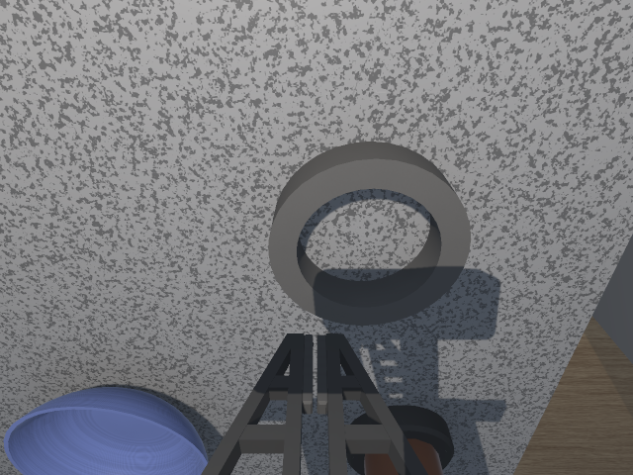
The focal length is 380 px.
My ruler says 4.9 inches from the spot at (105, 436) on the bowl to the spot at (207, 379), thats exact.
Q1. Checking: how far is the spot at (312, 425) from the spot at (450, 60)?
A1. 11.7 inches

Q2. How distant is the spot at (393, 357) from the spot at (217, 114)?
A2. 8.1 inches

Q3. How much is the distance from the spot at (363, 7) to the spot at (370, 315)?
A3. 6.2 inches

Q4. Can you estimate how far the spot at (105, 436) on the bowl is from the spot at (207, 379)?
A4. 4.9 inches

